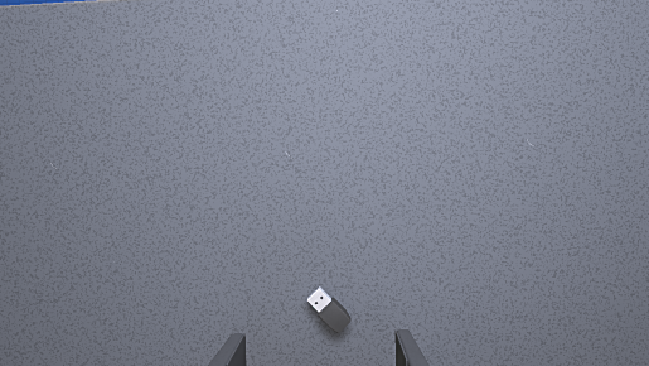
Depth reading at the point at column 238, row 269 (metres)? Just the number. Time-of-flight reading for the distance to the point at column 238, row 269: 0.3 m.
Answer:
0.3
